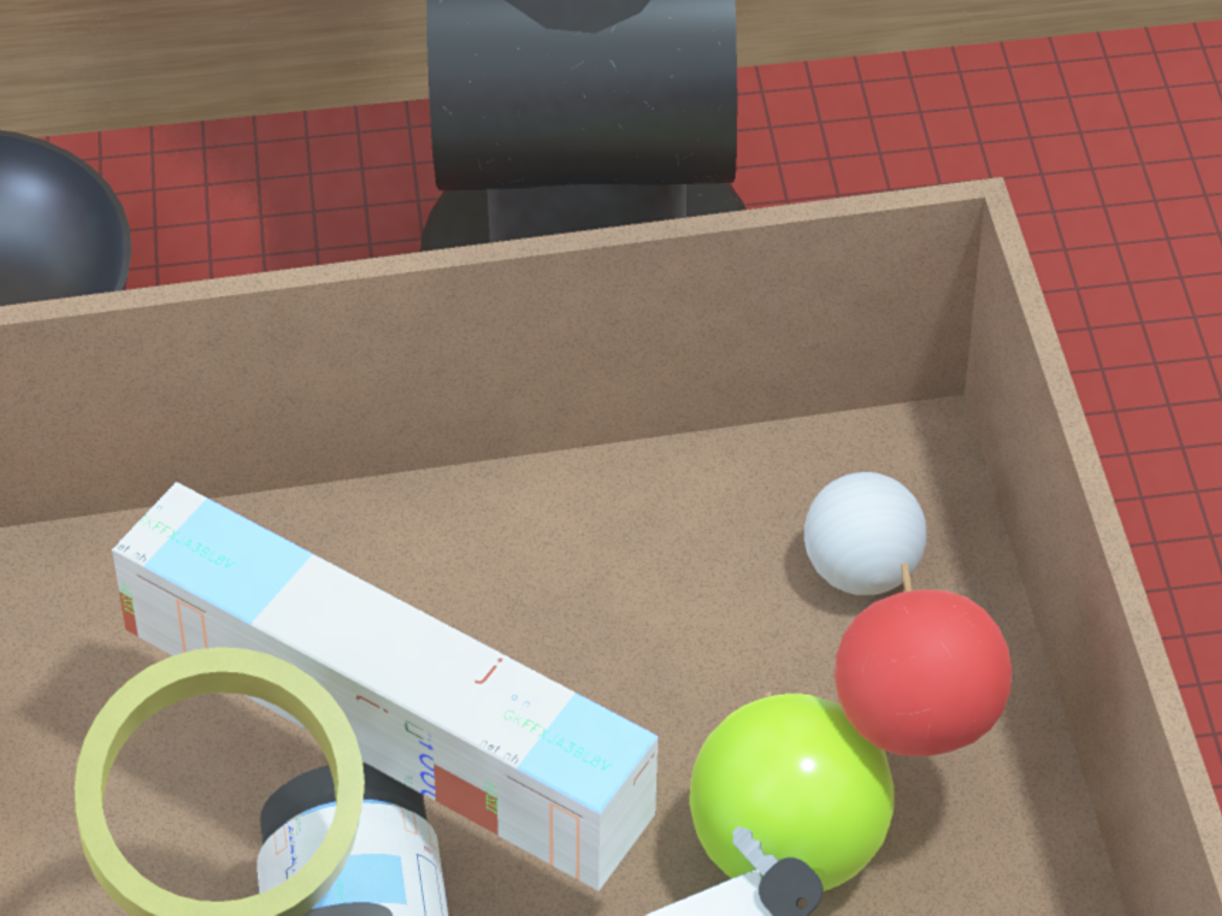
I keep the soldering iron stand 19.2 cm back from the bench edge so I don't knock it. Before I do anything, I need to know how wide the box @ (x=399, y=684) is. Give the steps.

Depth ≈ 108.0 cm
Edges: (354, 733), (422, 612)
Apparent span = √((422 - 354)² + (733 - 612)²) = 139 px
Focal length ≈ 3150 px
Real span = depth × apparent span / focal length = 108.0 × 139 / 3150 = 4.8 cm
